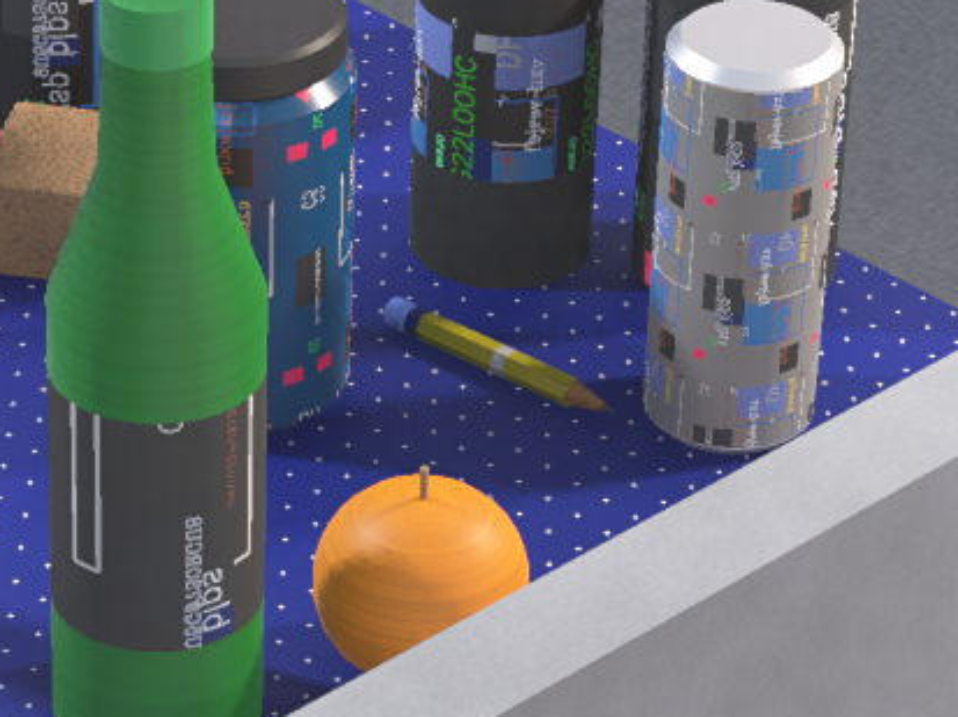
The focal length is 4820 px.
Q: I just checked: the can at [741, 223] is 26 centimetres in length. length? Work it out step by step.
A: Physical span = 26.0 cm, as given
Answer: 26.0 cm
